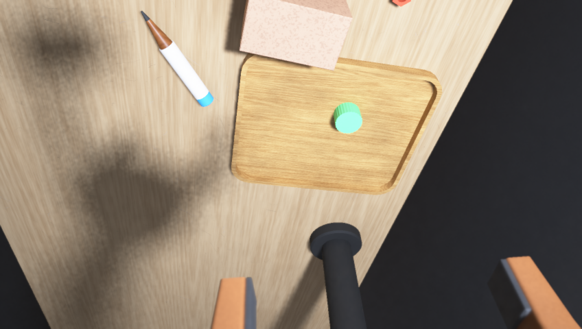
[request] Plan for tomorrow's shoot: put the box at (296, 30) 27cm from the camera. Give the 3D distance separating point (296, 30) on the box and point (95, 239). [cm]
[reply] 52.7cm
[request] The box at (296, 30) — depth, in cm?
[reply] 37.2cm
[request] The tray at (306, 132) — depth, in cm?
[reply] 54.4cm
